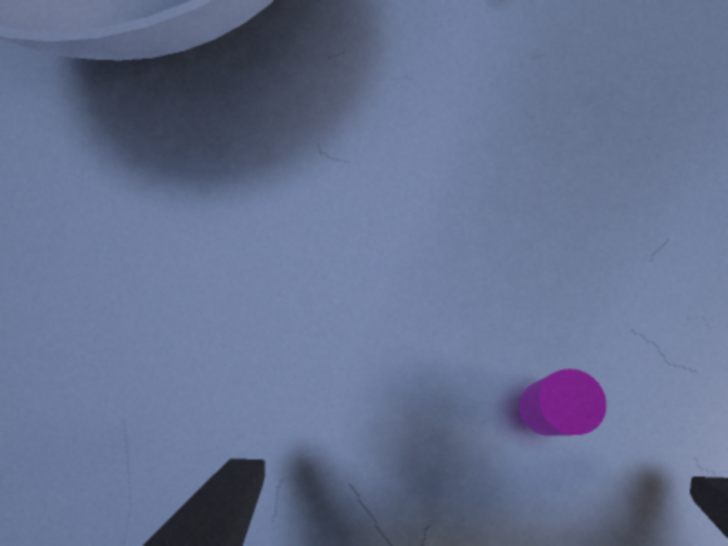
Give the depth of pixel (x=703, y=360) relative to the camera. approx. 14 cm
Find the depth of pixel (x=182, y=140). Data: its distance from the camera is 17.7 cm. 17.7 cm
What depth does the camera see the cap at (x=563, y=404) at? approx. 11.6 cm
